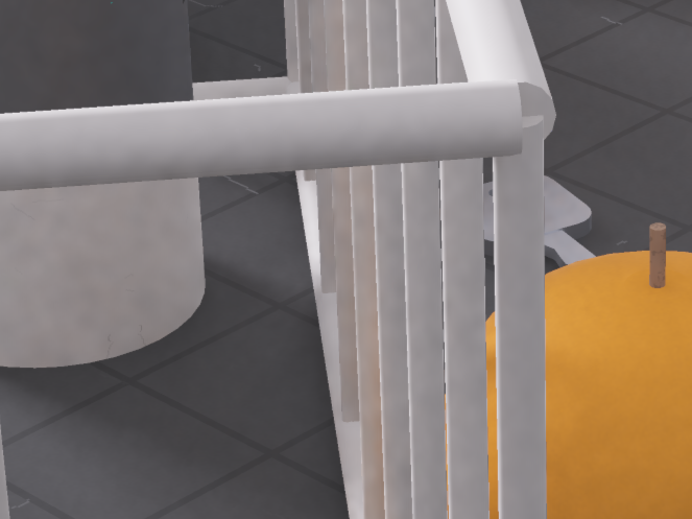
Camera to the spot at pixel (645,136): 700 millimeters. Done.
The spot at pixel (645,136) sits 700 millimeters from the camera.
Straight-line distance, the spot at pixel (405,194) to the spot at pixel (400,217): 56 millimeters.
